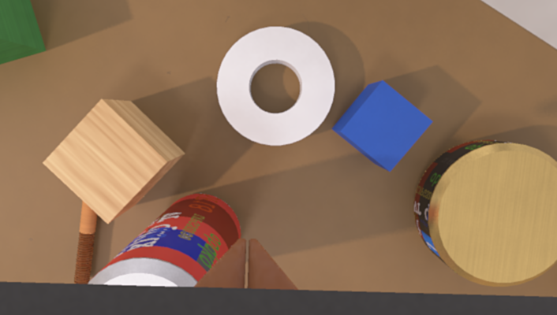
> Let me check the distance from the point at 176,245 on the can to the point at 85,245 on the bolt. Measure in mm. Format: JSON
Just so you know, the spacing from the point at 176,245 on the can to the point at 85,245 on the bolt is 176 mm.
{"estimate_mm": 176}
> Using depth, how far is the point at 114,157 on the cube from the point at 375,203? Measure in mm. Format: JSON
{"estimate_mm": 220}
